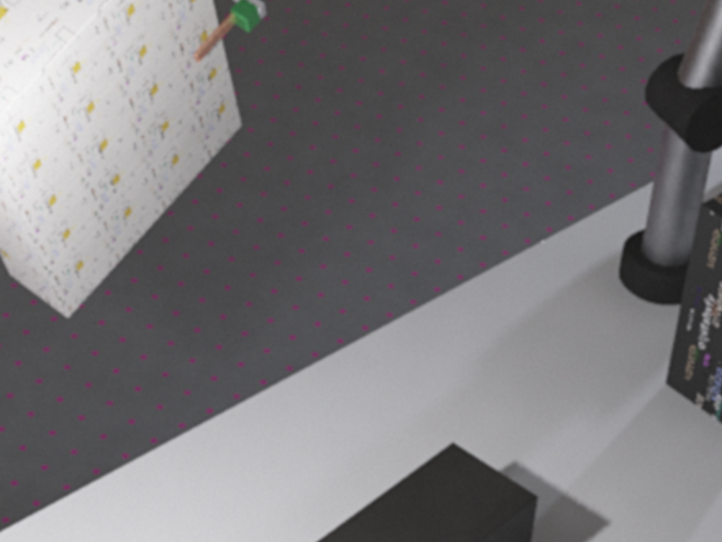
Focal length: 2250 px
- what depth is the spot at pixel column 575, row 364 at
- Roughly 1.97 meters
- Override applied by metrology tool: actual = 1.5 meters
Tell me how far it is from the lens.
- 1.5 meters
